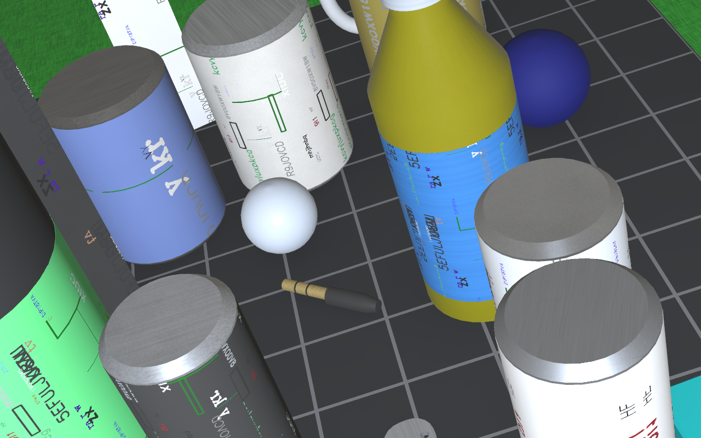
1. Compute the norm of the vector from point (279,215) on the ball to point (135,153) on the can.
about 3.3 inches
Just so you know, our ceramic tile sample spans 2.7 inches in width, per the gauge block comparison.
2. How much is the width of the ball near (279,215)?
about 1.6 inches
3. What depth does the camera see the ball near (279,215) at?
about 22.4 inches
